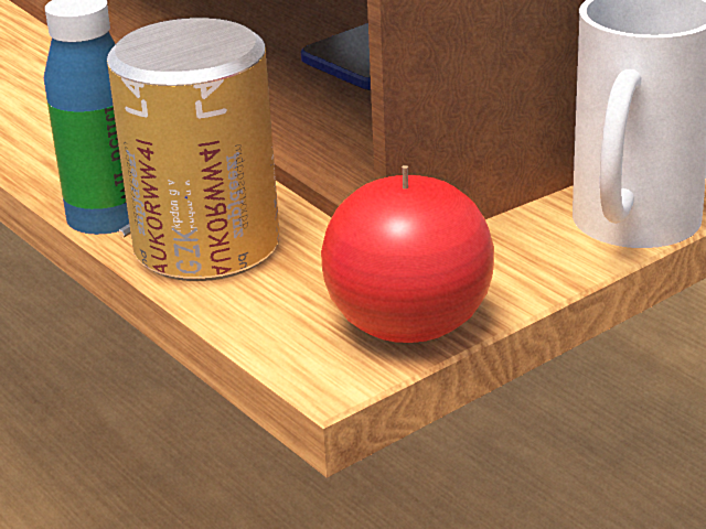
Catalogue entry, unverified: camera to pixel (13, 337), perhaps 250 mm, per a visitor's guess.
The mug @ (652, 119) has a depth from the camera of 697 mm.
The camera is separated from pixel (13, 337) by 1821 mm.
